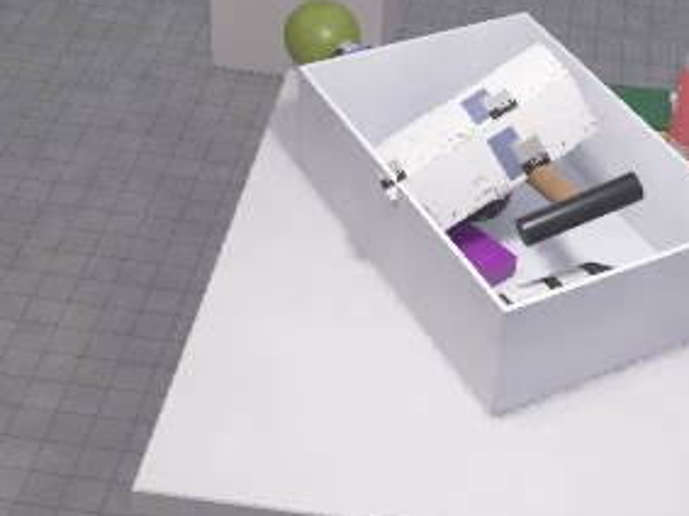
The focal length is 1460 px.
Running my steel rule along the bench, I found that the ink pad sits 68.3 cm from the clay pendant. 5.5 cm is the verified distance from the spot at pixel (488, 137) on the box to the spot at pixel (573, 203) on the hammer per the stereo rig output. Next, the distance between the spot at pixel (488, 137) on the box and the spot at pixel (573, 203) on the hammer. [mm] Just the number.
55

